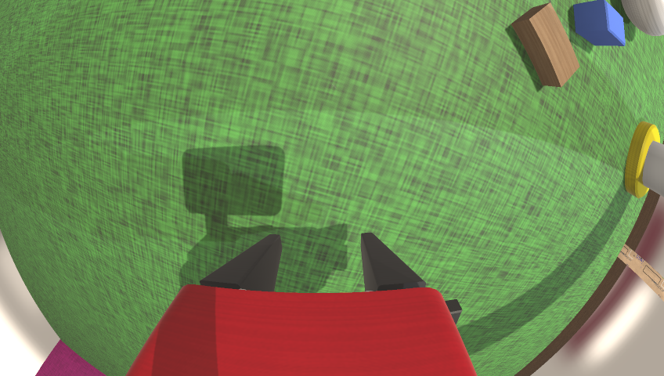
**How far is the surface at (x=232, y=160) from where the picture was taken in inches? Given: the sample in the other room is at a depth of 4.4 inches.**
approx. 5.3 inches

